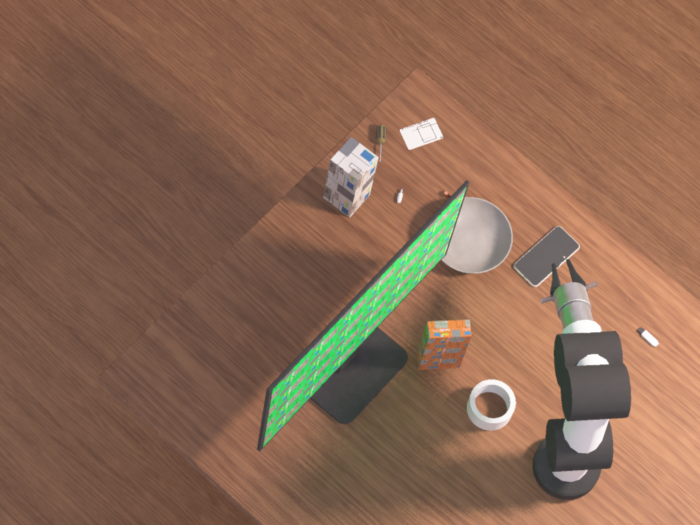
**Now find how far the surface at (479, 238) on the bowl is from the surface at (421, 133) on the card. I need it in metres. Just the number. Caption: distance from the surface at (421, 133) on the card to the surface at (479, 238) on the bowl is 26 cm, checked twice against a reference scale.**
0.26

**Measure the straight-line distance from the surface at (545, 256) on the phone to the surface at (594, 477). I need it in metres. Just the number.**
0.48

